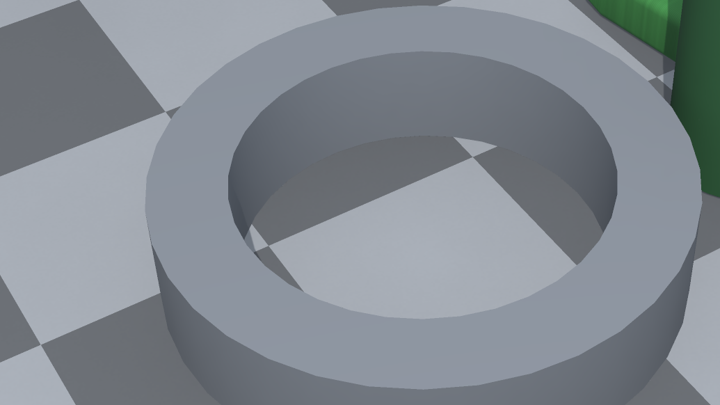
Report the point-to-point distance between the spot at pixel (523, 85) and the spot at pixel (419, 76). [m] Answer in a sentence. The straight-line distance between the spot at pixel (523, 85) and the spot at pixel (419, 76) is 0.023 meters.
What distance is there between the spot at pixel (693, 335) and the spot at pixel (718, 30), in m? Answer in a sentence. The segment joining the spot at pixel (693, 335) and the spot at pixel (718, 30) has a length of 0.06 meters.
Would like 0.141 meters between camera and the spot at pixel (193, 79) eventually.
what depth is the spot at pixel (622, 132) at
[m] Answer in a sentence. Measured from the camera, the spot at pixel (622, 132) is 0.317 meters away.
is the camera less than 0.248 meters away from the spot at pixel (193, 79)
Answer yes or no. no
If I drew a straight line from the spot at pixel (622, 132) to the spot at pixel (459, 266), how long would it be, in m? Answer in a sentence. The vector from the spot at pixel (622, 132) to the spot at pixel (459, 266) has a length of 0.043 meters.
